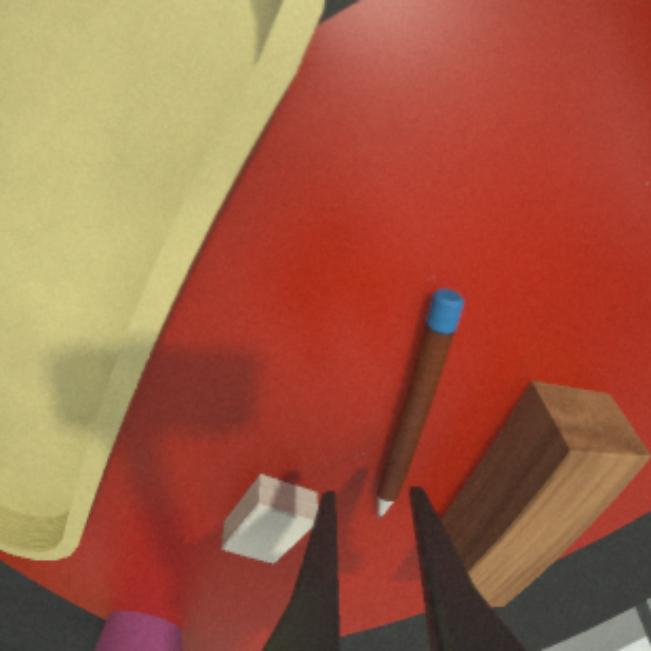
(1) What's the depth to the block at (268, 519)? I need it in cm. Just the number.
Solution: 16.1
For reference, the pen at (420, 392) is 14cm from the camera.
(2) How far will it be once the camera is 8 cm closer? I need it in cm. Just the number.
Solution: 6
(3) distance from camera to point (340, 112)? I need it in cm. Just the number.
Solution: 10.4
